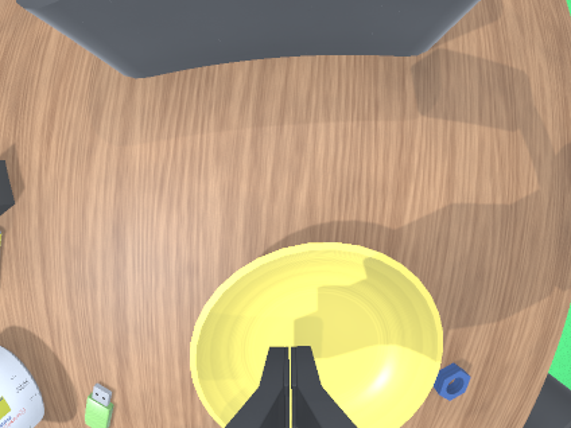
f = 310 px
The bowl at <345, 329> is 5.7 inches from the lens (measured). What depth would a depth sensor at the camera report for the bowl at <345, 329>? 5.7 inches
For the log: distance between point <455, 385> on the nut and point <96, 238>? 8.8 inches
